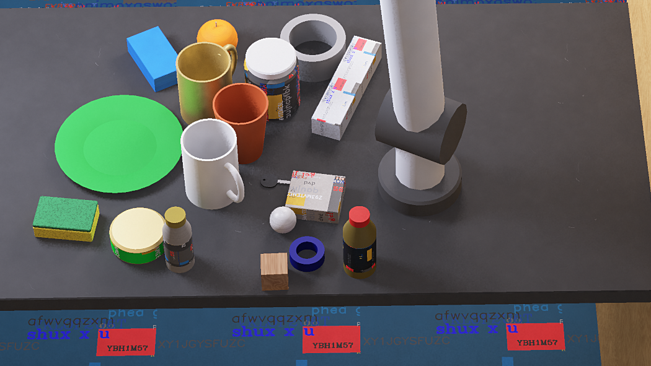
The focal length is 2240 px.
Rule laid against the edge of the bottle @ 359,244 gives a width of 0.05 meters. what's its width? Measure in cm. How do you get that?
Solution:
Physical span = 5.0 cm (as stated)
There's nothing to calculate: the width is 5.0 cm.
